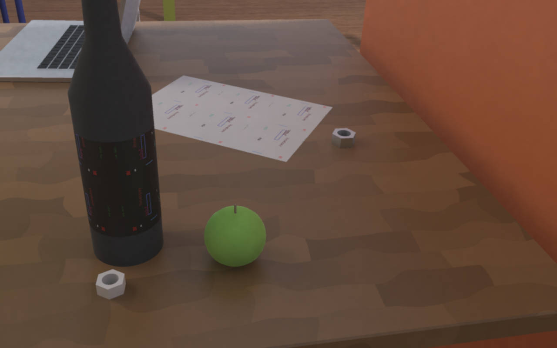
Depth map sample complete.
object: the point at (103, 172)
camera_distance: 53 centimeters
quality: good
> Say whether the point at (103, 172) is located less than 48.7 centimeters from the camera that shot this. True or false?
false
